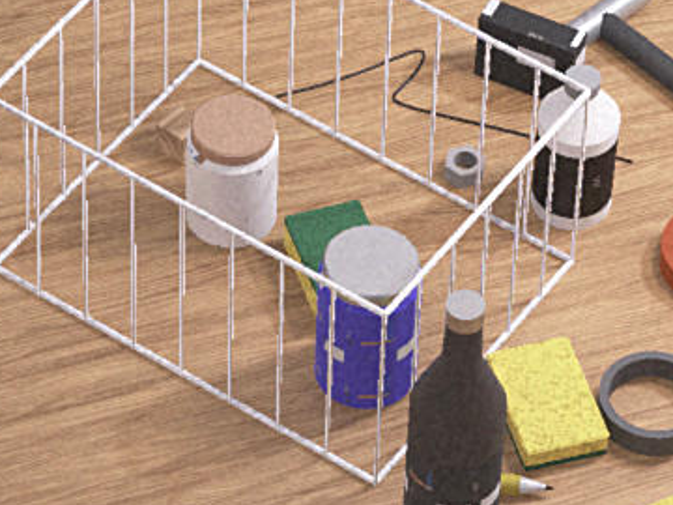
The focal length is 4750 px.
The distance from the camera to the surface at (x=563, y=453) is 3.85 m.
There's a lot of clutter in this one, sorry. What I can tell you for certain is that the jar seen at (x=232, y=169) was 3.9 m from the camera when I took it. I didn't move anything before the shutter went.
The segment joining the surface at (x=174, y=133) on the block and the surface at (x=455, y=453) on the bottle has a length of 0.52 m.
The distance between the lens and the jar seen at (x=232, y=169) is 3.9 m.
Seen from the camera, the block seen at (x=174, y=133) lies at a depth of 4.02 m.
